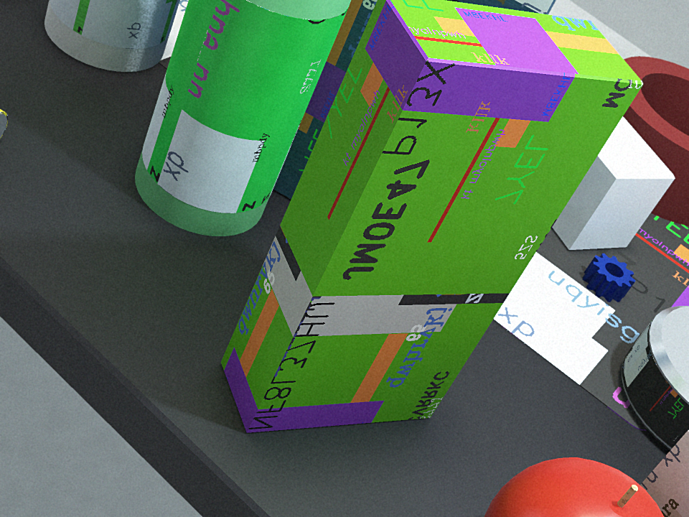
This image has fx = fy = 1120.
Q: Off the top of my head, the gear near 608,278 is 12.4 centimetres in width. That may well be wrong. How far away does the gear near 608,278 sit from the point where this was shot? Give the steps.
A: True span ≈ 2.4 cm
Edge pixels: (589, 265), (627, 291)
Apparent span = √((627 - 589)² + (291 - 265)²) = 46 px
Distance = focal length · true span / apparent span = 1120 · 2.4 / 46 = 58.4 cm
